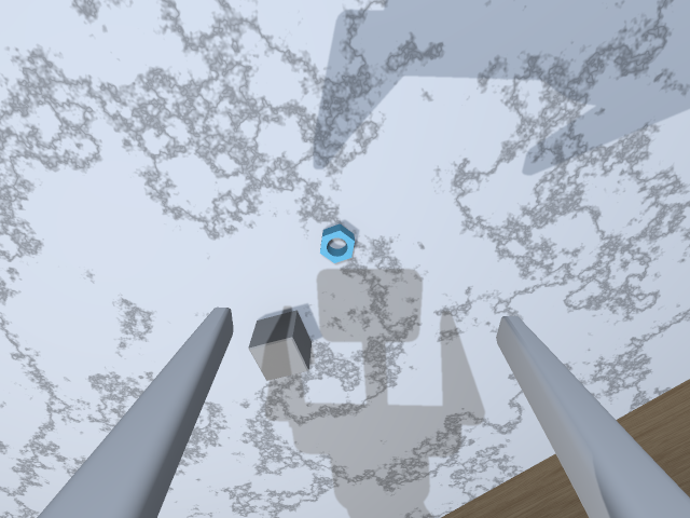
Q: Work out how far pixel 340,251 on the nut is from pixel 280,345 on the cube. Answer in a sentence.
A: I'd say 6.9 cm.
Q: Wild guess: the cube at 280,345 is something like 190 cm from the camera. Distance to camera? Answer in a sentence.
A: I'd say 24.1 cm.
